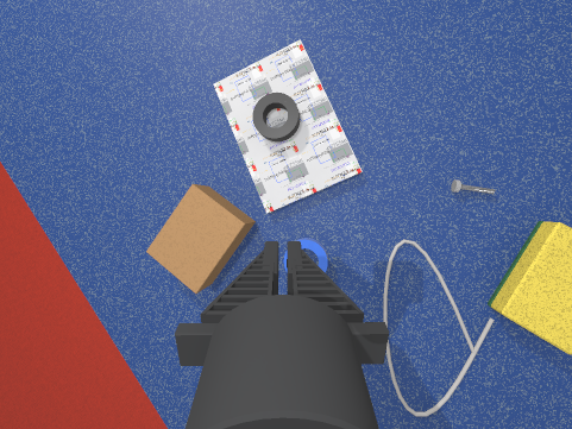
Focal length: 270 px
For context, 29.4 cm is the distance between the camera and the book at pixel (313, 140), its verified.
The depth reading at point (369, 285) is 30.2 cm.
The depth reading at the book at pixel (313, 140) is 29.4 cm.
